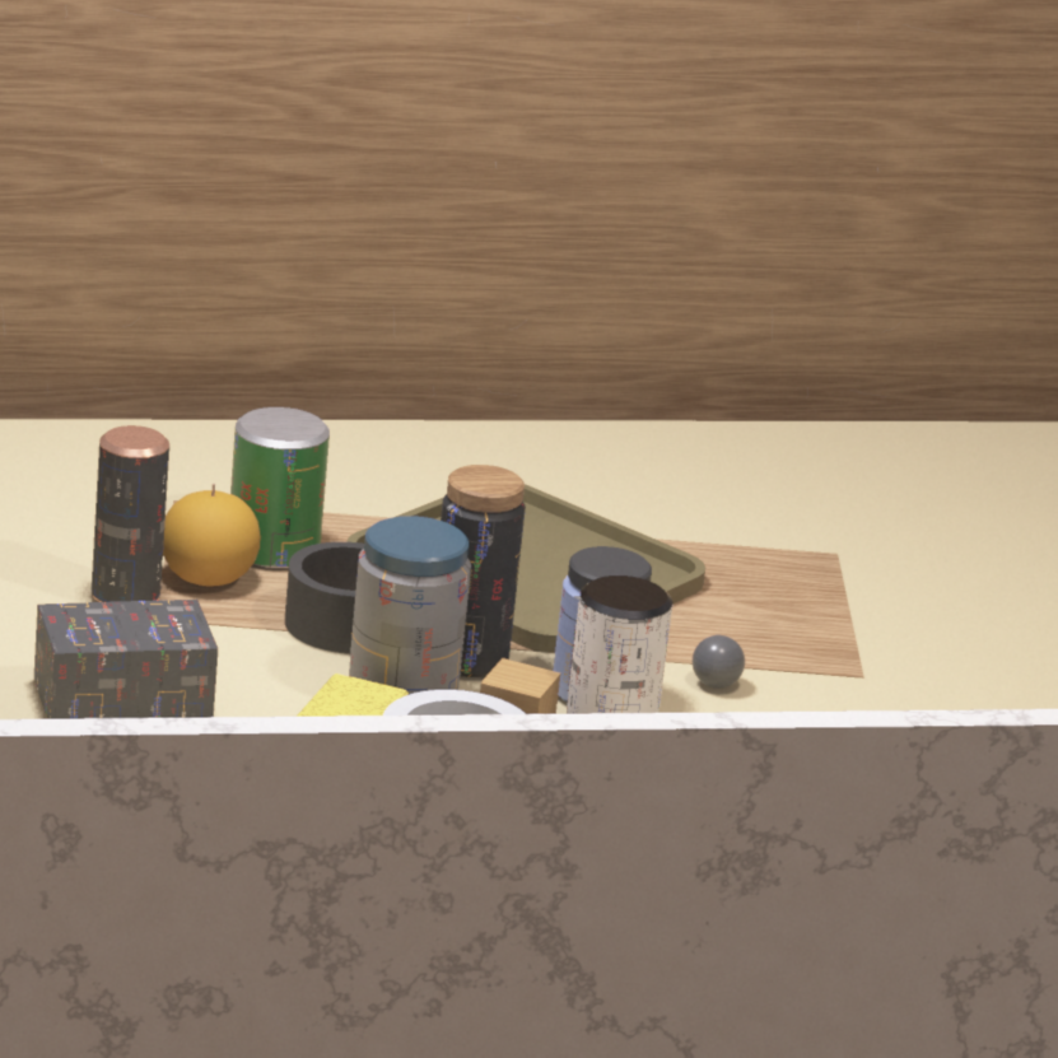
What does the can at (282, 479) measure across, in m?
About 0.07 meters
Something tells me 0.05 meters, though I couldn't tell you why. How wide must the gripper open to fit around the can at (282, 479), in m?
About 0.07 meters
